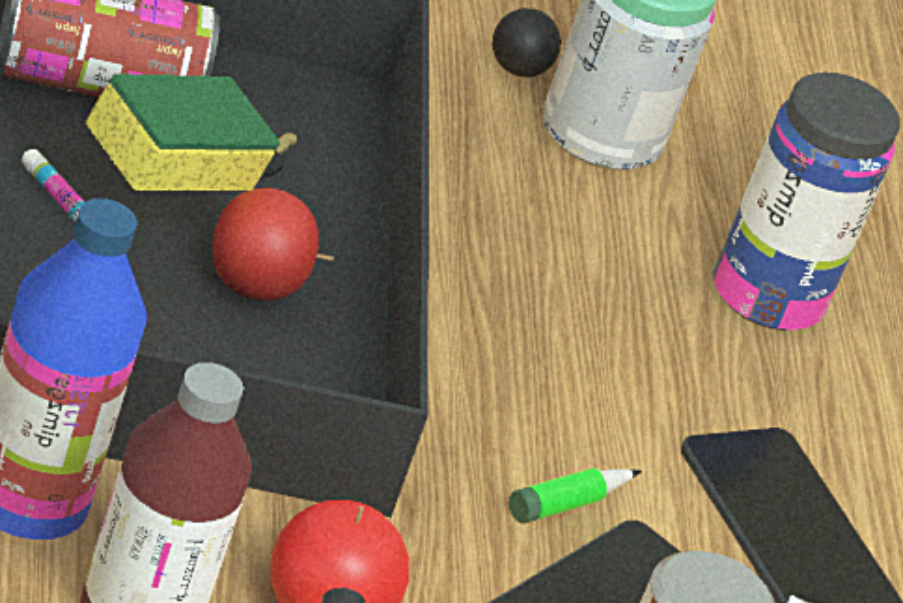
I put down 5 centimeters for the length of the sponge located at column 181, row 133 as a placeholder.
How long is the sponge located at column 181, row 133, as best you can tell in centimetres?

10

